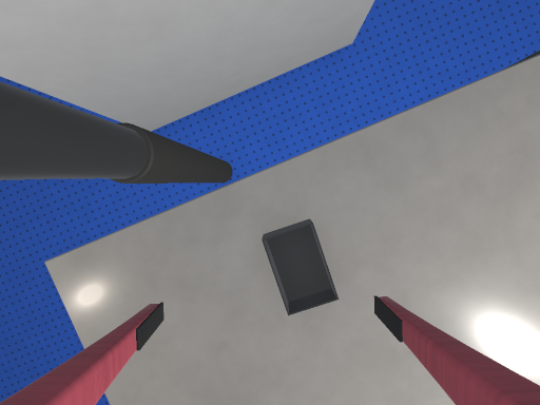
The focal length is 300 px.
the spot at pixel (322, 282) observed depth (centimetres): 46
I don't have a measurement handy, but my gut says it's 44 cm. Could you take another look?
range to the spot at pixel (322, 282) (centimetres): 46
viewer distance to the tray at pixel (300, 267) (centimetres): 46
